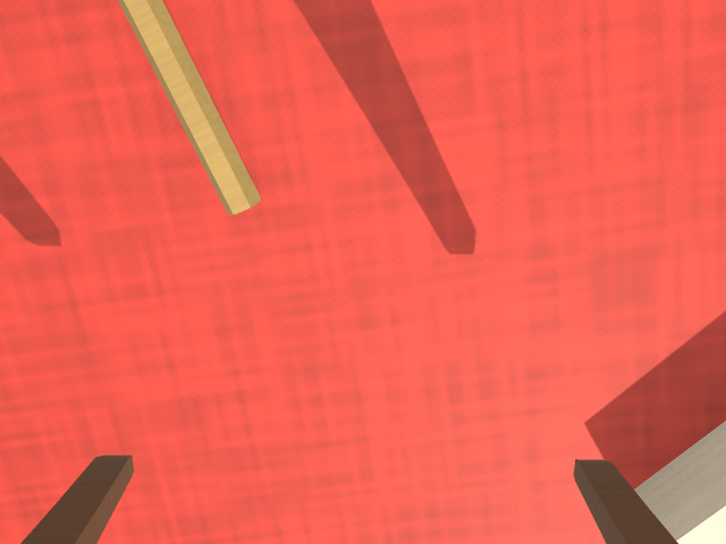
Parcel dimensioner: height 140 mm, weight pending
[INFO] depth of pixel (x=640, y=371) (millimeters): 141
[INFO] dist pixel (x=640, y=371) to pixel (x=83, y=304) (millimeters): 121
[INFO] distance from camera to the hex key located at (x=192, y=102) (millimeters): 118
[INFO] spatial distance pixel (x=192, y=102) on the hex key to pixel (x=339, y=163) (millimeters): 30
